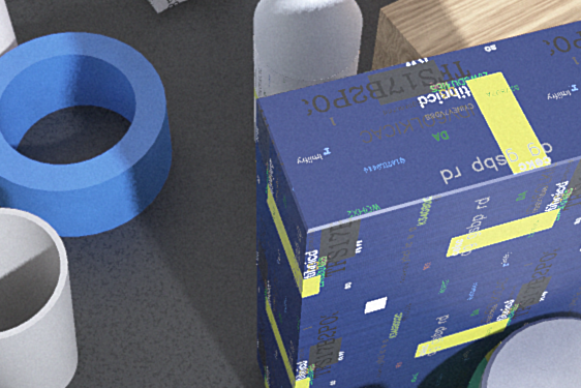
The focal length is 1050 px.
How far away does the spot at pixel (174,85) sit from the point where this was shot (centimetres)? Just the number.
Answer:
65
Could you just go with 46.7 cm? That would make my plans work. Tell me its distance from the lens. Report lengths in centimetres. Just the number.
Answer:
65
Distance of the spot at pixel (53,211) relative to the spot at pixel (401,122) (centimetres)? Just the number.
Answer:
27.1
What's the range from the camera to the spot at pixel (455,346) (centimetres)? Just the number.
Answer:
46.5
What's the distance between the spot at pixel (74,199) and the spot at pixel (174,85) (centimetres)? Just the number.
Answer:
12.2
